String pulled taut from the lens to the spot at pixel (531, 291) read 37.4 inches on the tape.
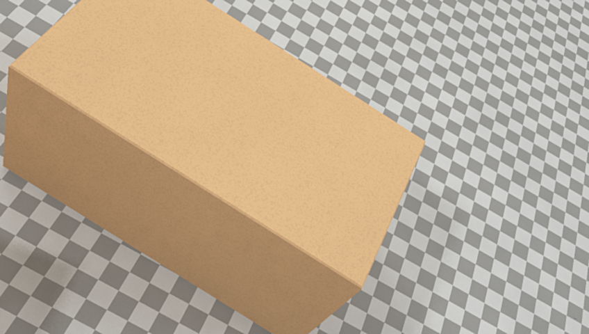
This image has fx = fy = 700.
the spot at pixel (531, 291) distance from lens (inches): 37.4
